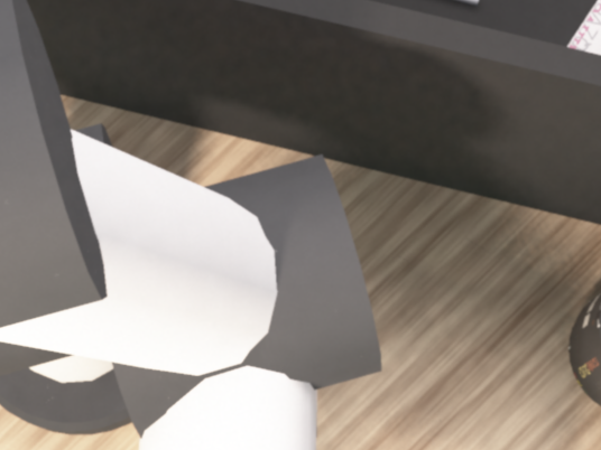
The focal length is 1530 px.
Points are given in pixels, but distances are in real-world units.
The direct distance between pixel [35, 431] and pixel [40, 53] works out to 41.2 cm.
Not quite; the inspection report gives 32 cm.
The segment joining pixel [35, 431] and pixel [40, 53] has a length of 32 cm.
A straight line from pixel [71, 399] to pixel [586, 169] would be 21.5 cm long.
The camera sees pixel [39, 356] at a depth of 46.6 cm.
